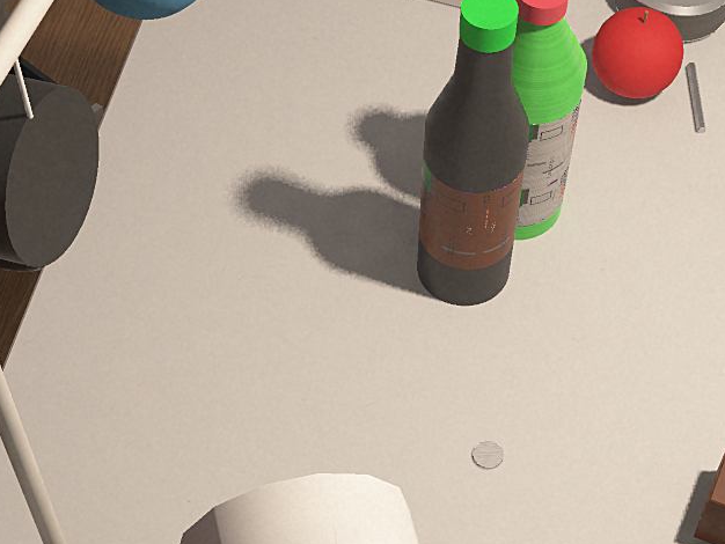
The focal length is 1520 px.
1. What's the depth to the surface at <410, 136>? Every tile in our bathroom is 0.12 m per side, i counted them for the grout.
1.05 m
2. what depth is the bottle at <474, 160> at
0.854 m
